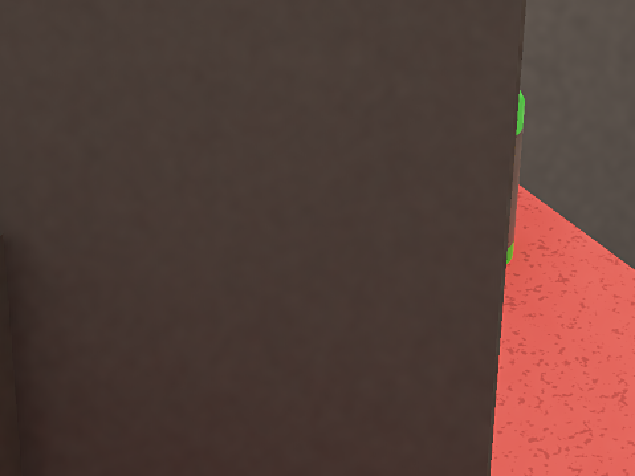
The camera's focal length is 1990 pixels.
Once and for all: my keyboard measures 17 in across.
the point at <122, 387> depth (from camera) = 43 in.
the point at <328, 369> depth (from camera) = 41 in.
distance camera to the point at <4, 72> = 40 in.
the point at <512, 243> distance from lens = 62 in.
